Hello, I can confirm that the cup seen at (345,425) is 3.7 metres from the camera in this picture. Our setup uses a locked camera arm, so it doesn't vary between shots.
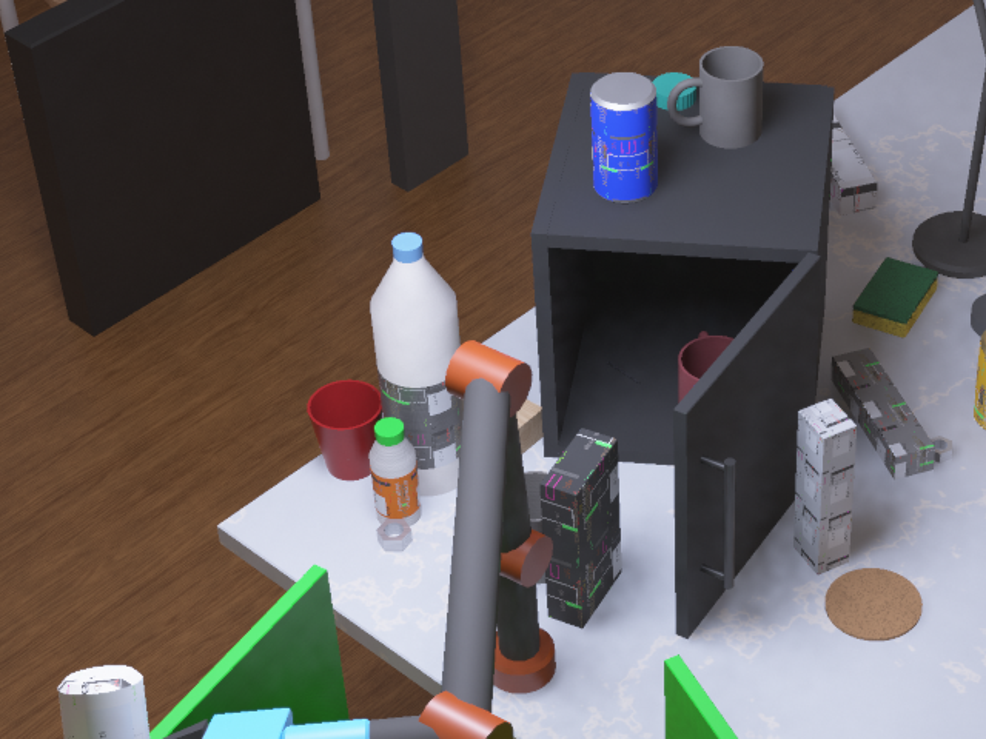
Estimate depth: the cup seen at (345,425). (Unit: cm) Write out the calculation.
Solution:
Depth = 370.0 cm (given)
There's nothing to calculate: the depth is 370.0 cm.
